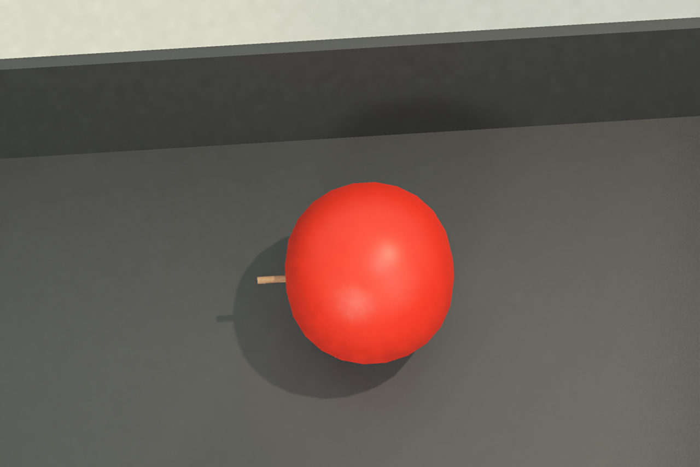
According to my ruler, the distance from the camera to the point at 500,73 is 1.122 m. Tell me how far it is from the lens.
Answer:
1.122 m
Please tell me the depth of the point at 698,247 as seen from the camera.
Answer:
About 1.152 m
